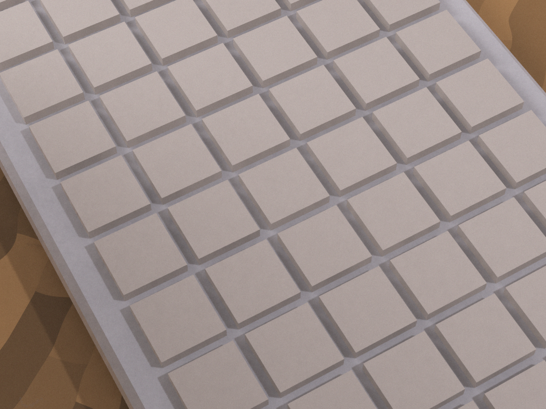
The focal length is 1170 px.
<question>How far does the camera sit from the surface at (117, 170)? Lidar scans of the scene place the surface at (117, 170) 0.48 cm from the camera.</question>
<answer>It looks closer to 28.3 cm, so I'd double-check that 0.48 cm.</answer>
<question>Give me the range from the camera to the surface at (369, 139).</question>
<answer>28.7 cm</answer>
